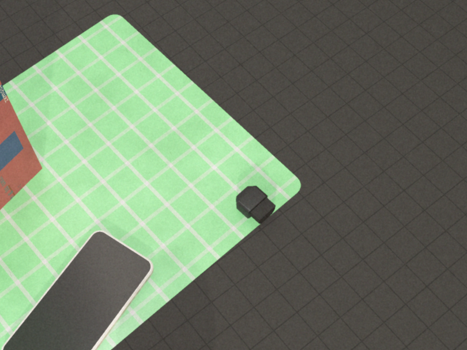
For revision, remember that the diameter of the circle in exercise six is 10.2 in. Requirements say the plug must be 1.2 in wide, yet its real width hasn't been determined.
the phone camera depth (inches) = 21.9
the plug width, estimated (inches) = 1.4
